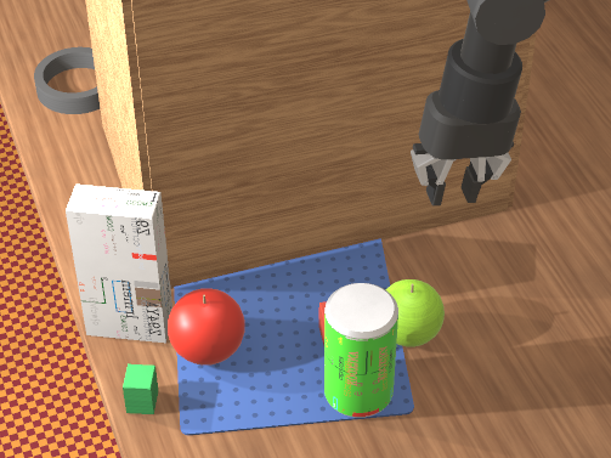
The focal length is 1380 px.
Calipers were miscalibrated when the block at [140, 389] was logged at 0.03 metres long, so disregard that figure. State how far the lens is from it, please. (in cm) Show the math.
Real span ≈ 4.6 cm
Opposite edges: (140, 365), (140, 413)
Apparent span = 413 - 365 = 48 px
Depth = focal length × real span / apparent span = 1380 × 4.6 / 48 = 132.2 cm
